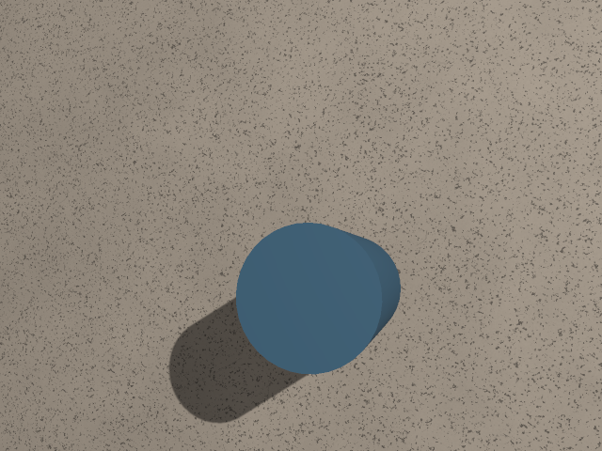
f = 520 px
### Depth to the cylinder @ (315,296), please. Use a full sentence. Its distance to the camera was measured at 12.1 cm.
The cylinder @ (315,296) is at a depth of 12.1 cm.

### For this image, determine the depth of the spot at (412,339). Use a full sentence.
Relative to the camera, the spot at (412,339) sits at a depth of 17.1 cm.

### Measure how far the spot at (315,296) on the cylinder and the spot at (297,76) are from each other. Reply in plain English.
Straight-line distance, the spot at (315,296) on the cylinder to the spot at (297,76): 9.8 cm.

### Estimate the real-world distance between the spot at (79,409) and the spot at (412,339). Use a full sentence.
The spot at (79,409) and the spot at (412,339) are 13.1 cm apart.

